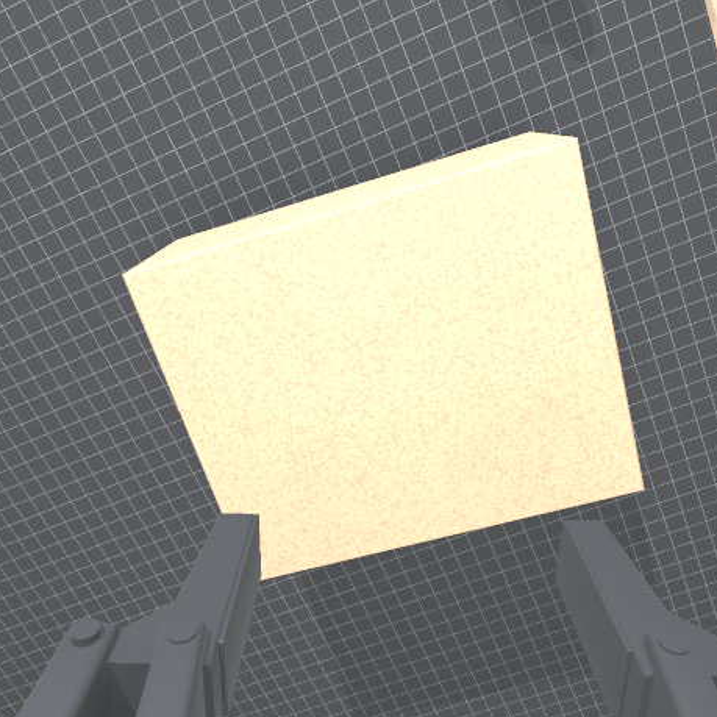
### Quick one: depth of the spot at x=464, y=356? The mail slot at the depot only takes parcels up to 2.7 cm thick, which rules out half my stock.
Close to 25.4 cm.

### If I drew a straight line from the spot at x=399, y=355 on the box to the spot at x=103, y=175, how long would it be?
They're about 16.7 cm apart.

